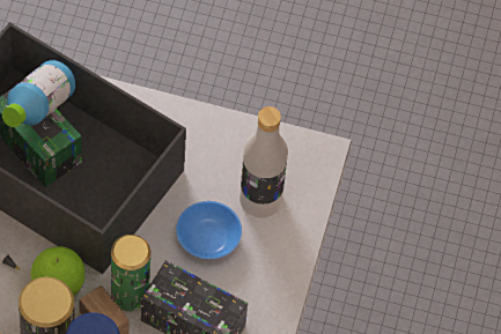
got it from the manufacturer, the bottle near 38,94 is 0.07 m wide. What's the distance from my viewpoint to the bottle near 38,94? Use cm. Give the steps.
Physical size ≈ 7.0 cm, as given
Edge pixels: (24, 80), (50, 111)
Size in the image = √((50 − 24)² + (111 − 80)²) = 40 px
Focal length ≈ 2640 px
Distance = focal length × physical size / size in the image = 2640 × 7.0 / 40 = 462.0 cm
